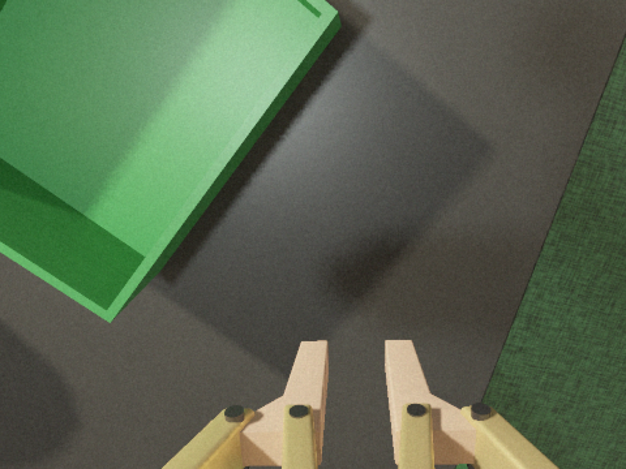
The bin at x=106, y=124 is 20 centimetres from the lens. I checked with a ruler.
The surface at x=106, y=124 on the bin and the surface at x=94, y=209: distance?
3.4 centimetres

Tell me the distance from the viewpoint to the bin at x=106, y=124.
20 centimetres

